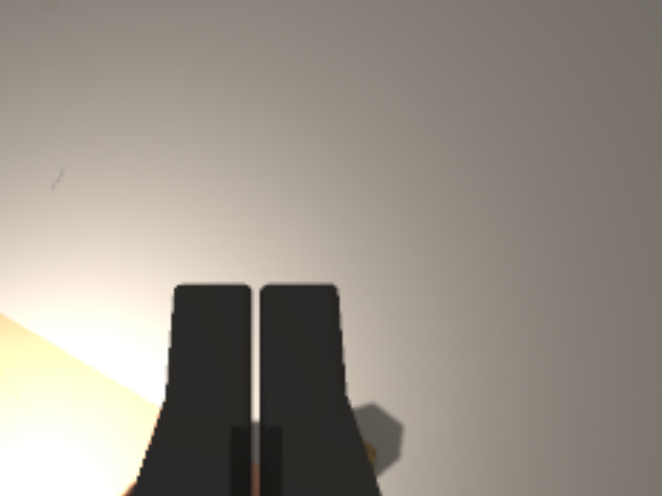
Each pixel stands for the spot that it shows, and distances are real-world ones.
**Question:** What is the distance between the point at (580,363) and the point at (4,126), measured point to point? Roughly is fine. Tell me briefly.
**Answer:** Roughly 12cm.

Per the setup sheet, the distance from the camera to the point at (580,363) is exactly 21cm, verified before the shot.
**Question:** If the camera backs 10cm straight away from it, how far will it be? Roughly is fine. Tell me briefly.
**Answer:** Going by the figure you gave, it's 31cm.

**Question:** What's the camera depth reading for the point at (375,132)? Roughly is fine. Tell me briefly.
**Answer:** It's 20cm away.

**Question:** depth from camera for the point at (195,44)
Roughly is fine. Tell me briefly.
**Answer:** 20cm from the camera.

